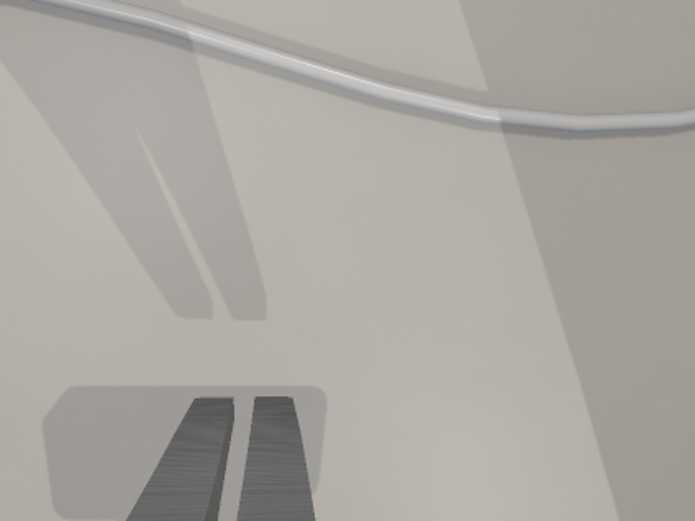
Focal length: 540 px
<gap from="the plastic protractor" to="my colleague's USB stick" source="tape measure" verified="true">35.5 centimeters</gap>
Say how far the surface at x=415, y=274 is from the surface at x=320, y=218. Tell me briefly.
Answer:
The distance is about 2.2 centimeters.
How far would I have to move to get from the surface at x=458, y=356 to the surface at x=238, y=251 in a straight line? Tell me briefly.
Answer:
The distance is about 5.2 centimeters.
